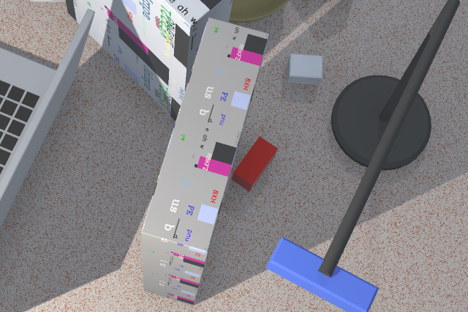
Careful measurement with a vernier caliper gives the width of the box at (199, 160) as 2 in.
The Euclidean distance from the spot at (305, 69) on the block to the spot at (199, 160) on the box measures 13 in.
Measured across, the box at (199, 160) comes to 2 in.
